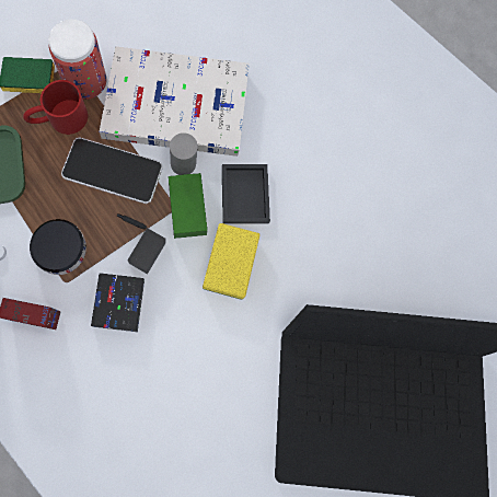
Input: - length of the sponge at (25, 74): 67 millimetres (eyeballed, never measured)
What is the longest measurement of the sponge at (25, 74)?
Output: around 91 millimetres
